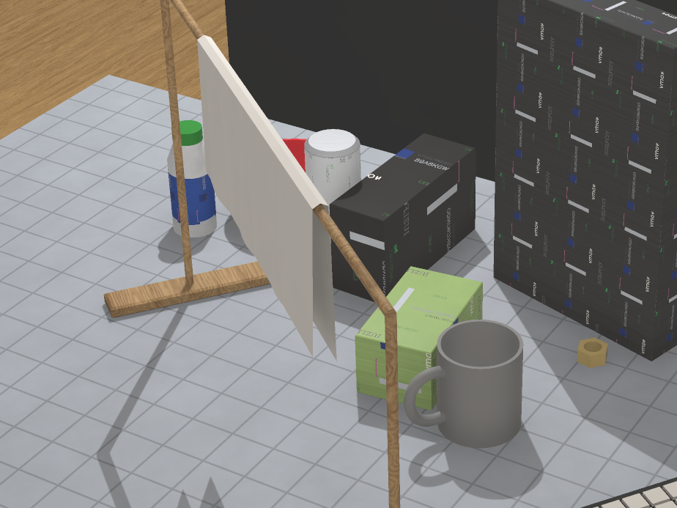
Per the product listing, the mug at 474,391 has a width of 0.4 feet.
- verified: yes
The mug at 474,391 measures 0.4 feet across.
